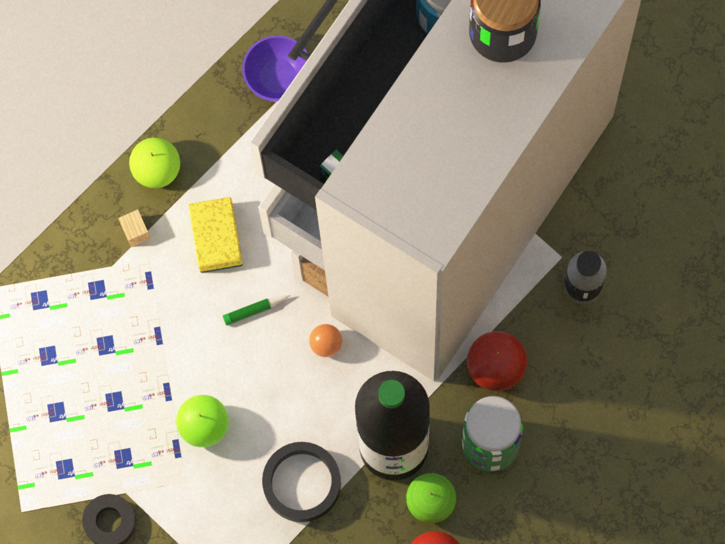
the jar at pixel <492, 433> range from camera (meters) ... 2.91
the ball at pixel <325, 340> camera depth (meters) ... 3.04
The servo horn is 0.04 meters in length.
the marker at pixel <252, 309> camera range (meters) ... 3.08
